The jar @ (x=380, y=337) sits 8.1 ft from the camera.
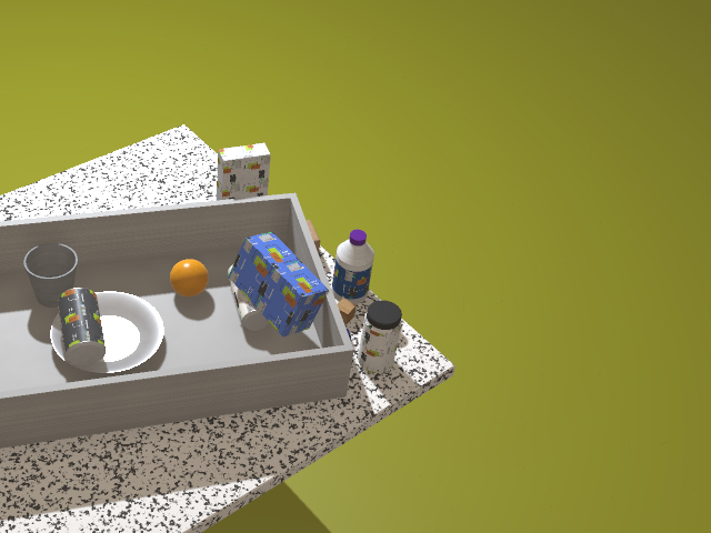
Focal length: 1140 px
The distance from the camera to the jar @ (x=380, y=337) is 8.1 ft.
